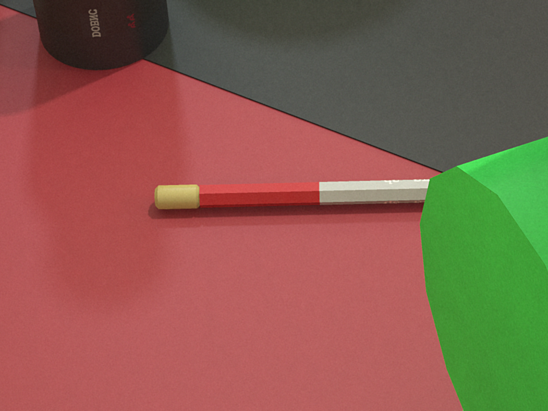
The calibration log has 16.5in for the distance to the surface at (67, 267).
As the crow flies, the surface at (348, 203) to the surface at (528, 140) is 2.1in.
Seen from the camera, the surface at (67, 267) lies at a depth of 16.5in.
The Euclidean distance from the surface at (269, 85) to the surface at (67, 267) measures 3.2in.
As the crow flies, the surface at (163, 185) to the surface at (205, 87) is 1.7in.
